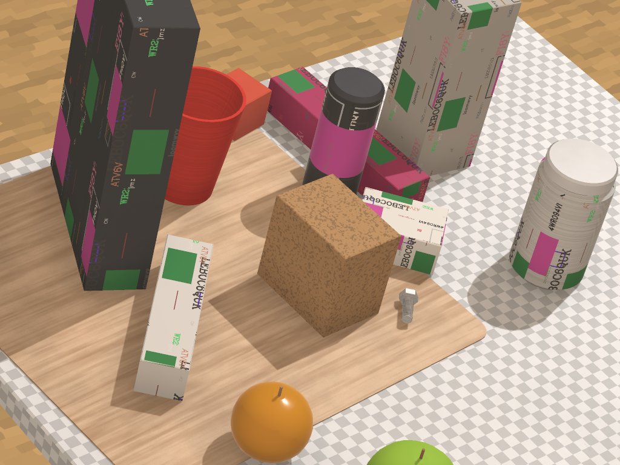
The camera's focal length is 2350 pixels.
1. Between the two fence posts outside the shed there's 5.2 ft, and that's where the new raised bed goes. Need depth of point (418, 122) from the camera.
7.4 ft.
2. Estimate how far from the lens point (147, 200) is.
6.6 ft.
